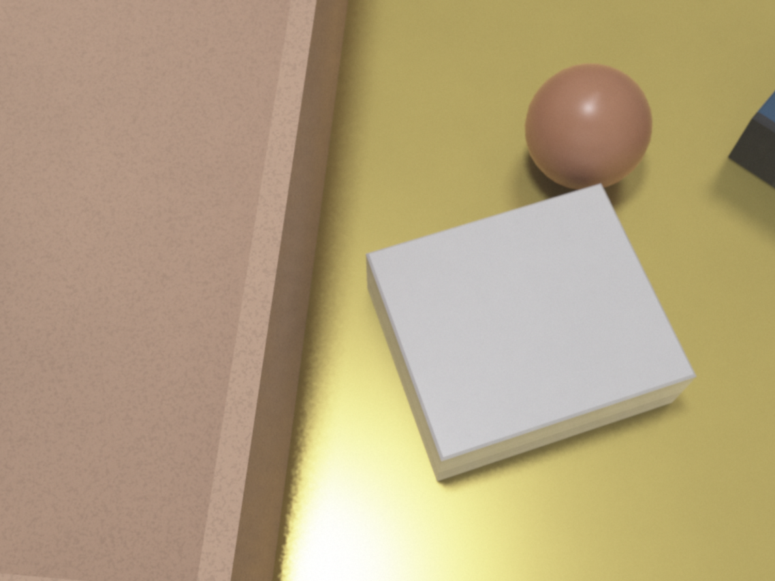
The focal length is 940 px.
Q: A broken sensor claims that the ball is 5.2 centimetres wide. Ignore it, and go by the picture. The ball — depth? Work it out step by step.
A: Physical span: about 4.1 cm
Endpoints: (525, 132), (652, 119)
Apparent span = sqrt((652 - 525)^2 + (132 - 119)^2) = 128 px
Distance from the camera = focal length * physical span / apparent span = 940 * 4.1 / 128 = 30.1 cm
